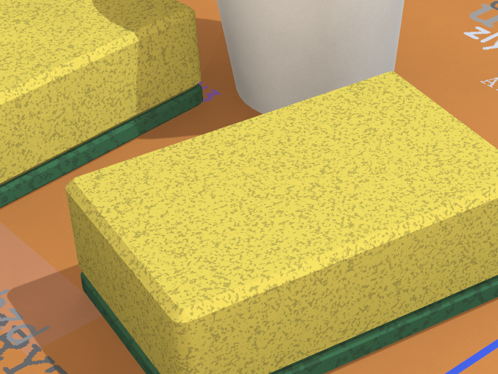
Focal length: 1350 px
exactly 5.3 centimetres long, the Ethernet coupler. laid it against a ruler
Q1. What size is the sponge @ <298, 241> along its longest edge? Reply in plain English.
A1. It's about 10 centimetres long.

